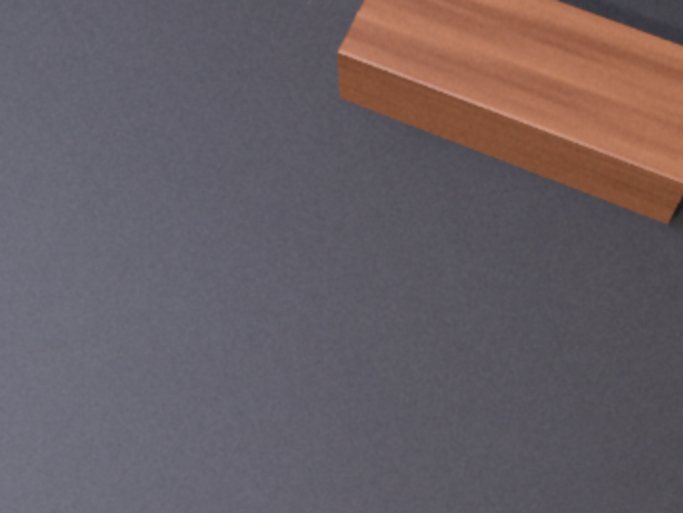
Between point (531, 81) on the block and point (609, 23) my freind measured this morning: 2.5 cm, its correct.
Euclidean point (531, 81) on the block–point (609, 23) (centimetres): 2.5
